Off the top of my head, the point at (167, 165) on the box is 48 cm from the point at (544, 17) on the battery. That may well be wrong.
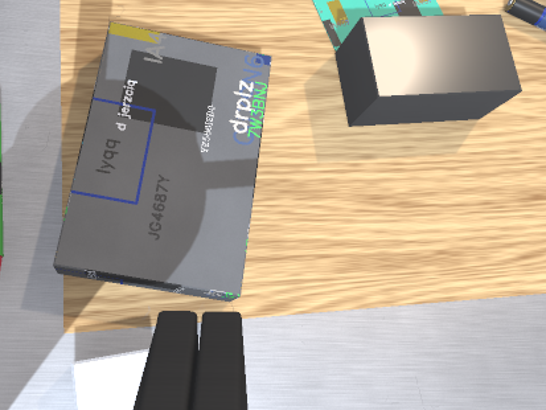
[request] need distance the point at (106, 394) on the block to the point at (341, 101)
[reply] ~21.9 cm
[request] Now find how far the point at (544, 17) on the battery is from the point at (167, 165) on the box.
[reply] ~28.4 cm
